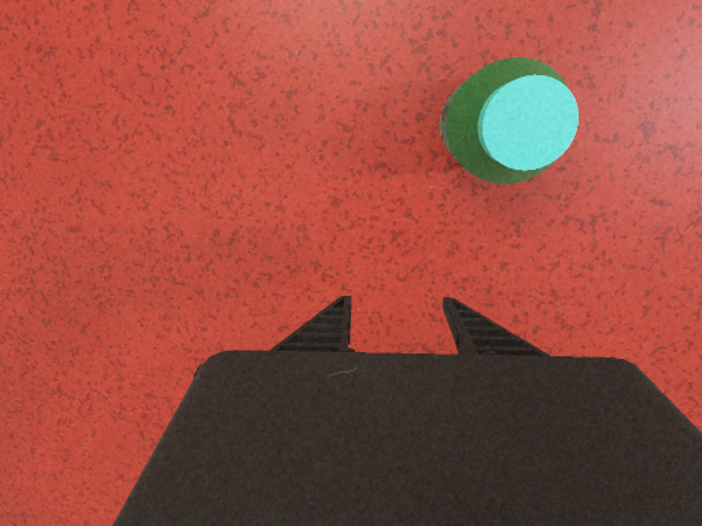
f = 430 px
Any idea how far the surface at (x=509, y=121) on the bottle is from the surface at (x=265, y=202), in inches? About 6.8 inches
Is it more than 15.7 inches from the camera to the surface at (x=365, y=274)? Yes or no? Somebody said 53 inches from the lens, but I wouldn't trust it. No
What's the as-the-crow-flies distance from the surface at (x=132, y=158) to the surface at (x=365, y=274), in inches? About 6.7 inches
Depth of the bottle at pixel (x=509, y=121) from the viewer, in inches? About 5.6 inches
